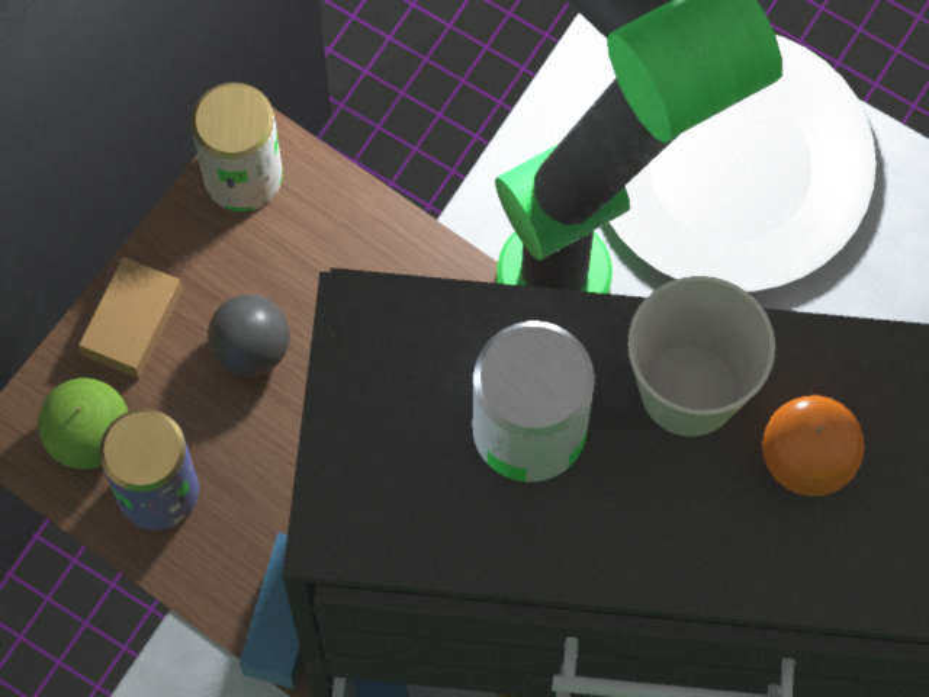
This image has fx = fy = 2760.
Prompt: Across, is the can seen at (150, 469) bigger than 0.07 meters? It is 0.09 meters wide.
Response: yes

